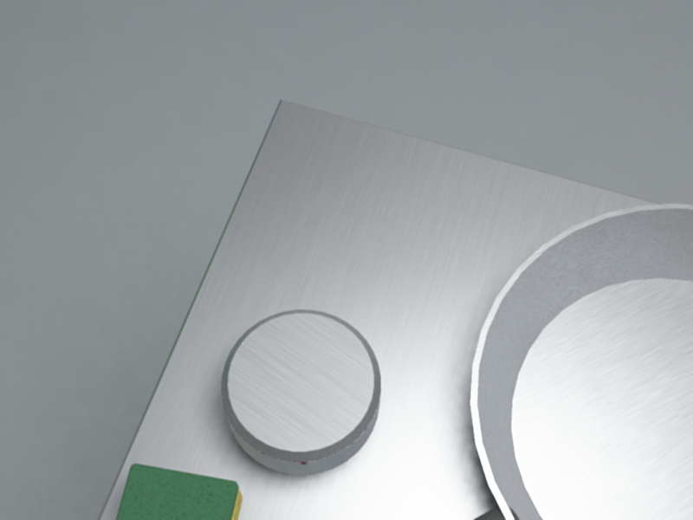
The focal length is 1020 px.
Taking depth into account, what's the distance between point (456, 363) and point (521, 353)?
It comes to 3.7 centimetres.
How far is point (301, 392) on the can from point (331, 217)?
It comes to 13 centimetres.
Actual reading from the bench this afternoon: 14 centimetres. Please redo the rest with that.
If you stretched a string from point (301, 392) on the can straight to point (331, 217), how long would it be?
It comes to 14 centimetres.
